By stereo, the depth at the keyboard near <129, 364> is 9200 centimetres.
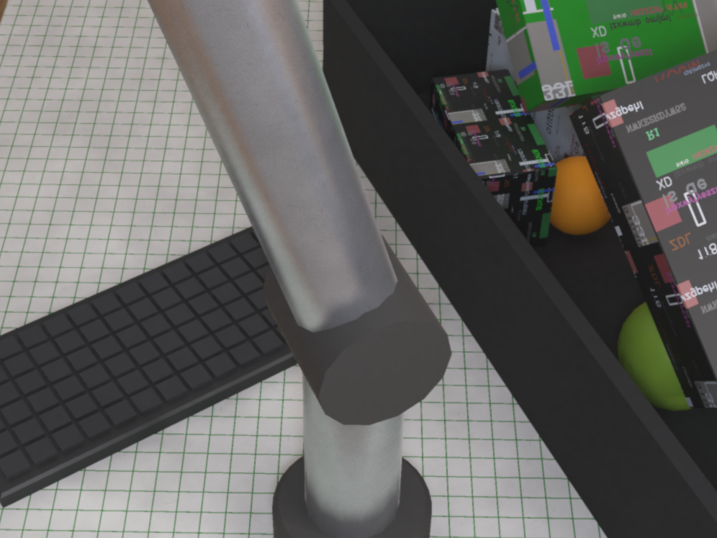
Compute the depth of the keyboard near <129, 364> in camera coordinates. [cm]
Roughly 94.7 centimetres. The 9200 centimetres figure must have the wrong number or unit.
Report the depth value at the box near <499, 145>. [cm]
102.1 centimetres
